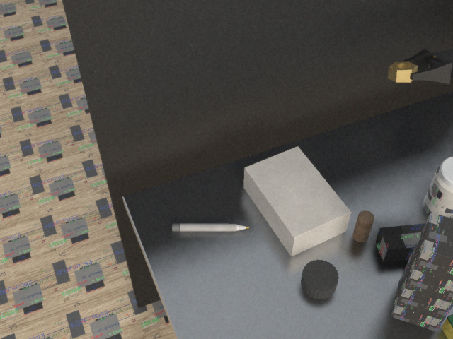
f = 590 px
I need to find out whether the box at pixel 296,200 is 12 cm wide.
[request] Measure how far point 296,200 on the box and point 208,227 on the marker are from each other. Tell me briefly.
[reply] Just about 16.3 cm.
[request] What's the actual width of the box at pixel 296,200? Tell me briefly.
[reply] Looks like 12.7 cm.
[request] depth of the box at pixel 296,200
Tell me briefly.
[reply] Somewhere near 103.4 cm.
